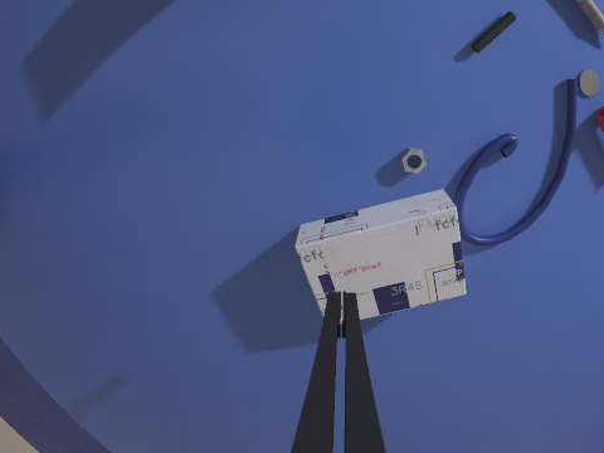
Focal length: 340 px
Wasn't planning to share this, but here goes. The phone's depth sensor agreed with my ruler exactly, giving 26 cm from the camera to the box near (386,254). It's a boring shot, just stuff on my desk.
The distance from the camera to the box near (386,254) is 26 cm.
